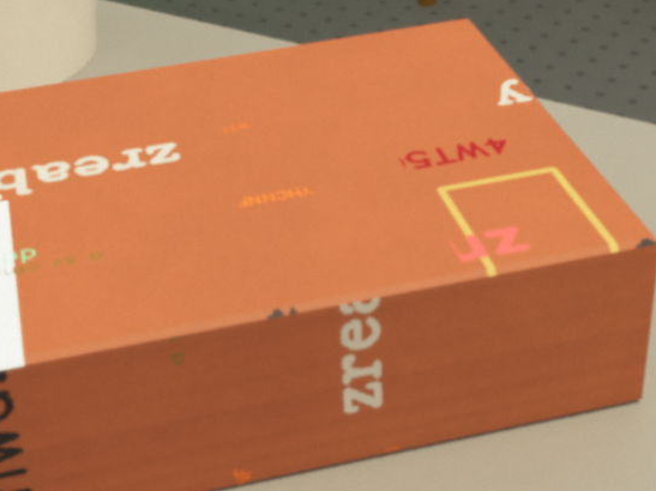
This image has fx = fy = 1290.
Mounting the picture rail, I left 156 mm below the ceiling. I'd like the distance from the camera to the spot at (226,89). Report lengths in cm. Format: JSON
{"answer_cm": 20.6}

